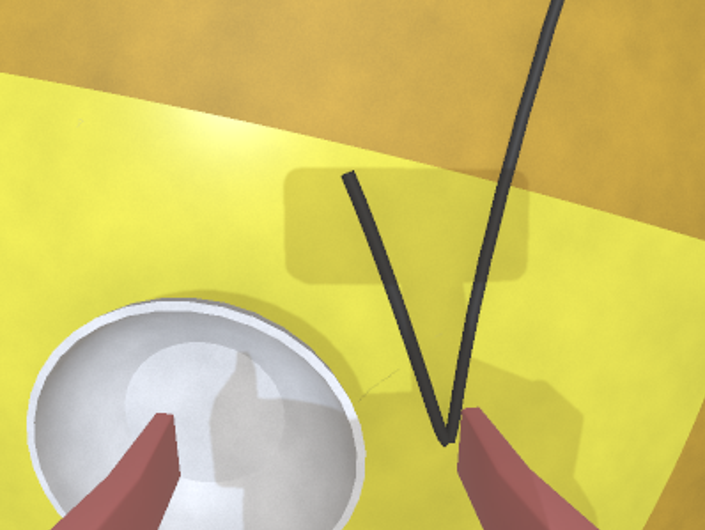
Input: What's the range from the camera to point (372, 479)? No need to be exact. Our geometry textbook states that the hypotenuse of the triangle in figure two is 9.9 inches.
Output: 9 inches
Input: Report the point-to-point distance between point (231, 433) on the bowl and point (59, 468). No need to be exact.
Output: 3 inches
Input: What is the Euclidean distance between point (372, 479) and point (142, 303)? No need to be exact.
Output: 5 inches
